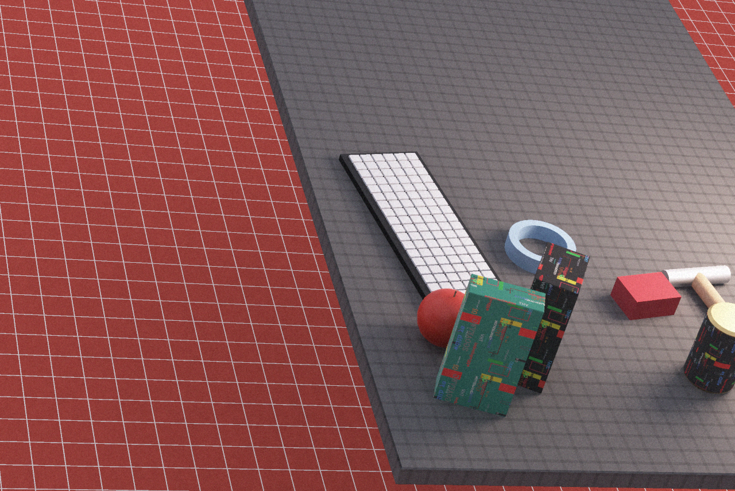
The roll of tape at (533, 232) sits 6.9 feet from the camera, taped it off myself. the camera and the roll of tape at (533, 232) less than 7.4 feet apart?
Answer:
Yes
